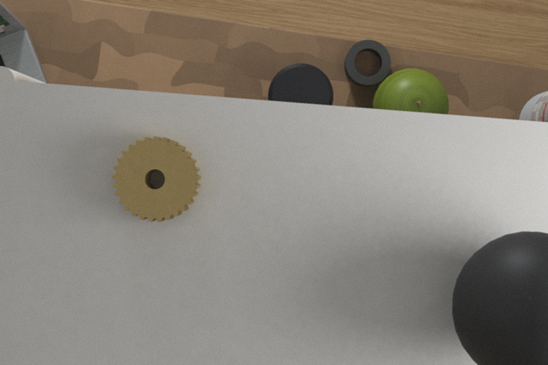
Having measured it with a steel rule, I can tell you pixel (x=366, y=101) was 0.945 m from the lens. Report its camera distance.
0.945 m.
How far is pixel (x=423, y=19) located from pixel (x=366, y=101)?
~1.1 m.
